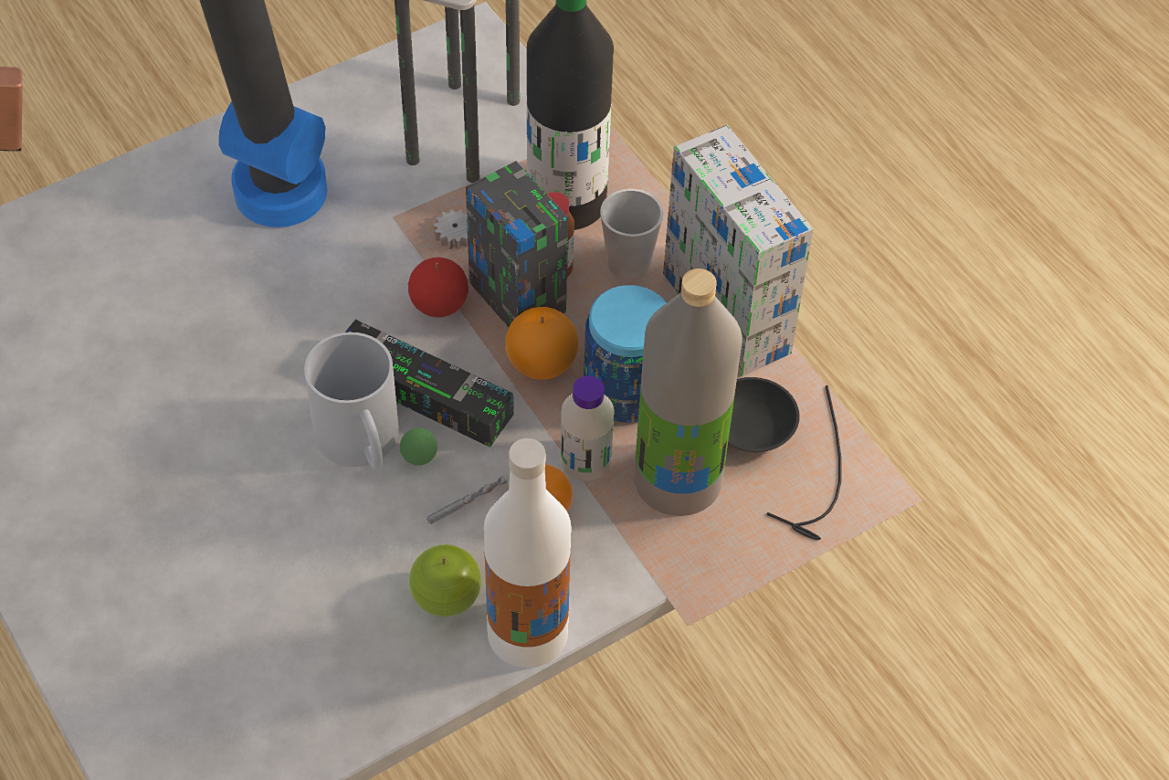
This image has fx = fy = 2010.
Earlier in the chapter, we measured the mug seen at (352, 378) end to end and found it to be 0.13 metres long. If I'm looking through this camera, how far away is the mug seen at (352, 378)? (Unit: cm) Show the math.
True size = 13.0 cm, as given
Edges: (345, 332), (357, 466)
Size in pixels = √((357 − 345)² + (466 − 332)²) = 135 px
Distance from the camera = focal length × true size ÷ size in pixels = 2010 × 13.0 ÷ 135 = 193.6 cm
